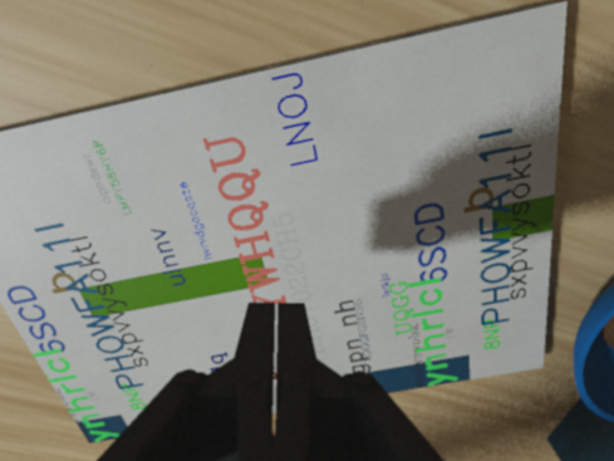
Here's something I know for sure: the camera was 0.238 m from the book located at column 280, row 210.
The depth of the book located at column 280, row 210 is 0.238 m.
